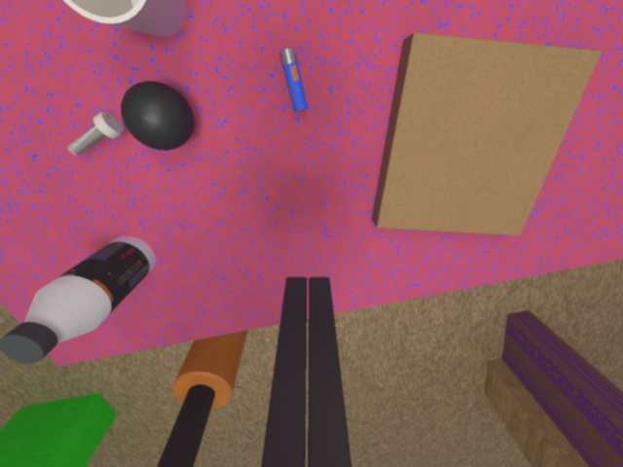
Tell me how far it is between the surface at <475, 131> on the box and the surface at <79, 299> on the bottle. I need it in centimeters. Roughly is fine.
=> 39
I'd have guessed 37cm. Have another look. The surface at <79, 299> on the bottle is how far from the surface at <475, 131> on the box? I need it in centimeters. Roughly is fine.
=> 39
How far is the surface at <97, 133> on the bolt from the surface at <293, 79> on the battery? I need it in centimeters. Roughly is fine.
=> 19
